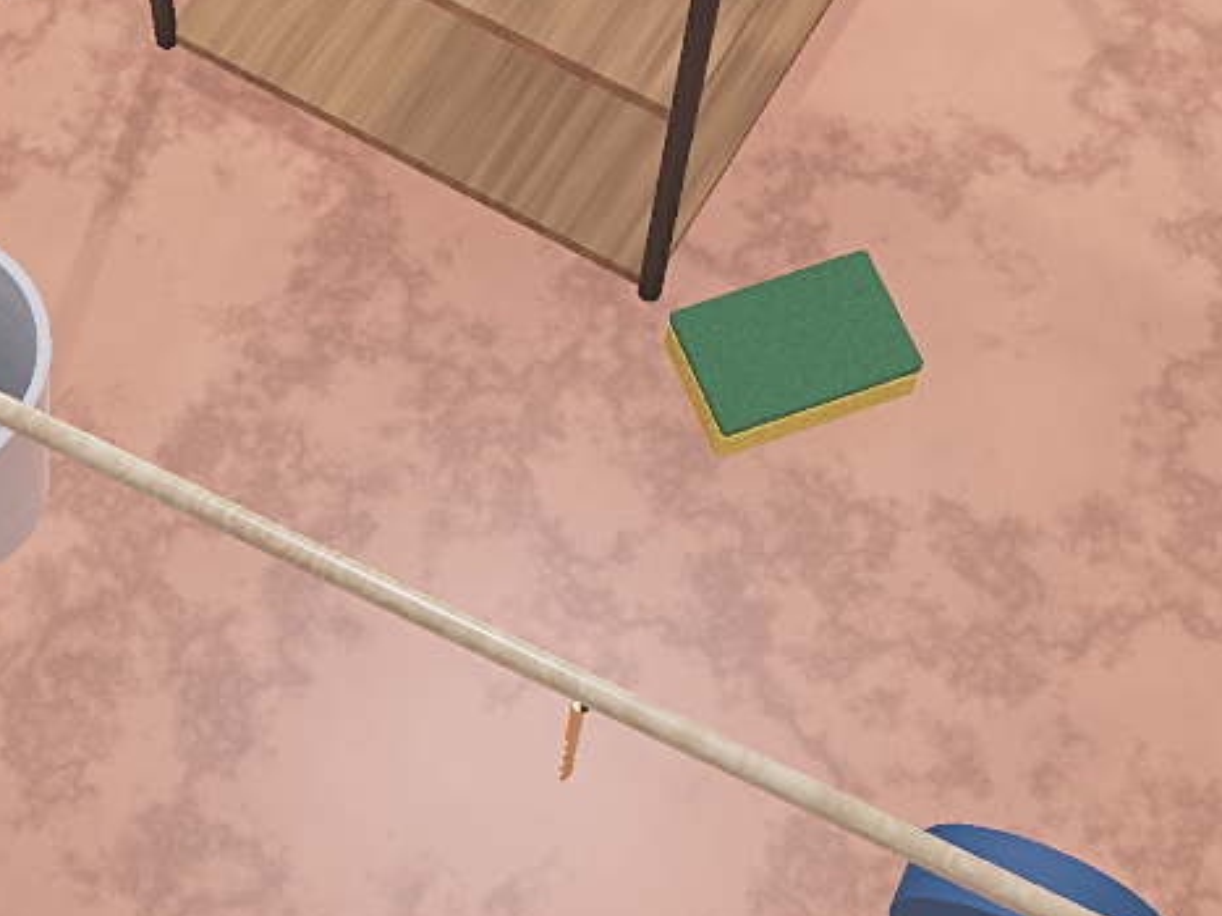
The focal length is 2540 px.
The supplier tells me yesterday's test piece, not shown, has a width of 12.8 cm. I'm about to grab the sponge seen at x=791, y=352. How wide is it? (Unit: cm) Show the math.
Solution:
Distance from the camera ≈ 101.9 cm
Edges: (769, 281), (818, 425)
Span in pixels = √((818 - 769)² + (425 - 281)²) = 152 px
Real span = distance from the camera × span in pixels / focal length = 101.9 × 152 / 2540 = 6.1 cm
